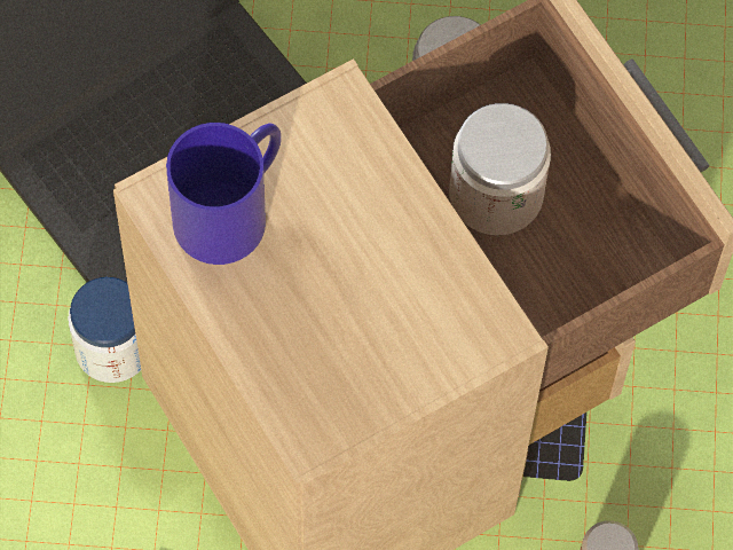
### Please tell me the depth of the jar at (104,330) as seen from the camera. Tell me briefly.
Estimated at 8.9 feet.

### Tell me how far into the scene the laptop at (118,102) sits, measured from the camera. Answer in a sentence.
It's about 9.6 feet away.

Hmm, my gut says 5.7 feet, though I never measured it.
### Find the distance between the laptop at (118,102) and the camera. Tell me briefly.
Maybe 9.6 feet.

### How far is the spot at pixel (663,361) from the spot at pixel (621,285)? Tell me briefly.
roughly 1 foot

